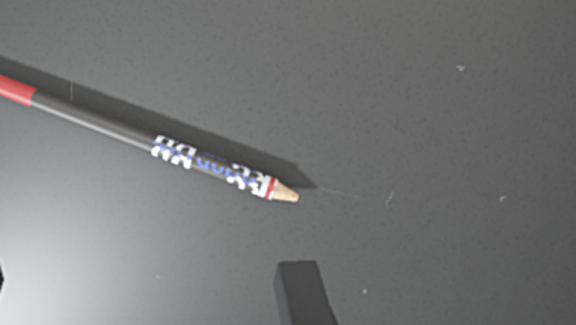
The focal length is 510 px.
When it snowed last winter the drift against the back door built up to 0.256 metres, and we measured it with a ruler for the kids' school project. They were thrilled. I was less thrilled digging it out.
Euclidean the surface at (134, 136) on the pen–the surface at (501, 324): 0.168 metres
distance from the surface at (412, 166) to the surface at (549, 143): 0.054 metres
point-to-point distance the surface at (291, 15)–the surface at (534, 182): 0.109 metres
